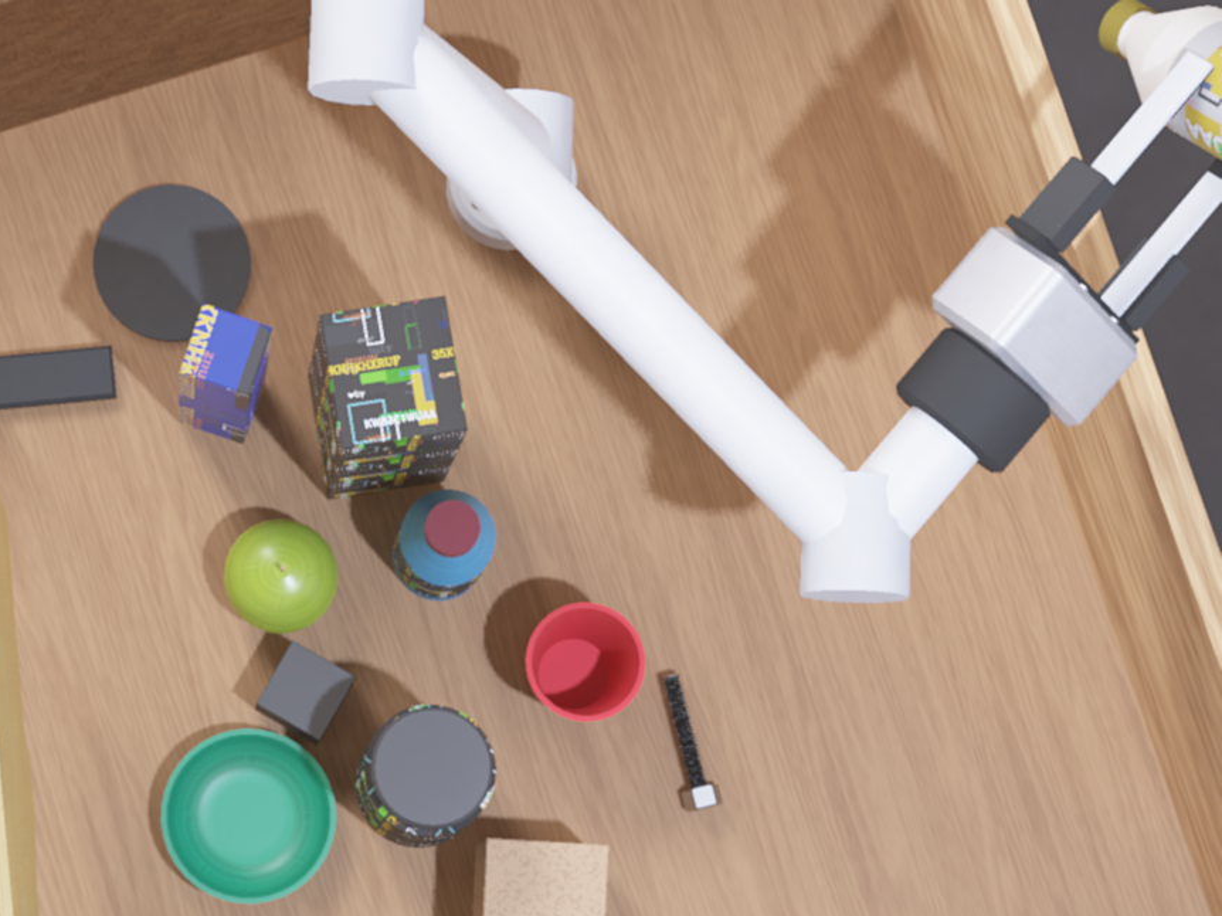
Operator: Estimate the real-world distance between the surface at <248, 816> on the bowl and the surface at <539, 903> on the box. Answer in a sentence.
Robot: The vector from the surface at <248, 816> on the bowl to the surface at <539, 903> on the box has a length of 0.18 meters.
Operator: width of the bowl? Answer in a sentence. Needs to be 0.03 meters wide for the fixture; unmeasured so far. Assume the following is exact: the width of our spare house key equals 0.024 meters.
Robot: The bowl measures 0.1 meters across.
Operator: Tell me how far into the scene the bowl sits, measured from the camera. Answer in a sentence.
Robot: The camera sees the bowl at a depth of 2.46 meters.
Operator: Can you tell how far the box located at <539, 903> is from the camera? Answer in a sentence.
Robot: The z-distance from the camera to the box located at <539, 903> is 2.37 meters.
